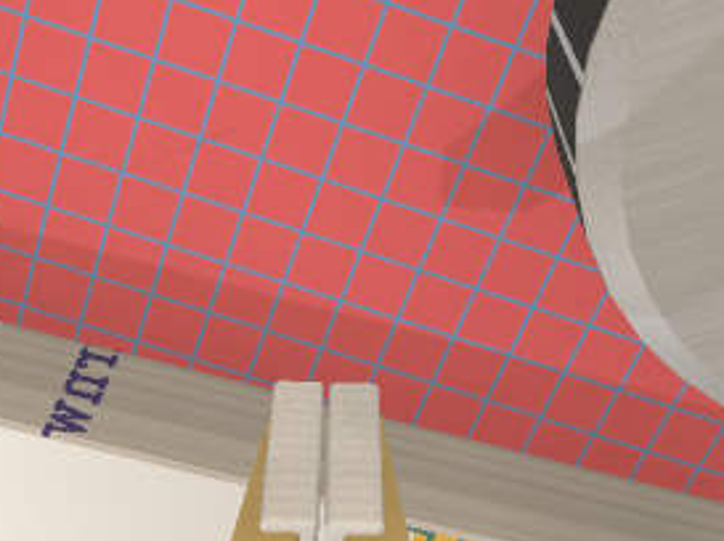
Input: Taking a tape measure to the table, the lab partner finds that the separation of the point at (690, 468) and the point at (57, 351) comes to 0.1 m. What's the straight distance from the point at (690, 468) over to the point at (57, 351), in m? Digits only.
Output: 0.1
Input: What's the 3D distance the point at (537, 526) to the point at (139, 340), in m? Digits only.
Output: 0.065
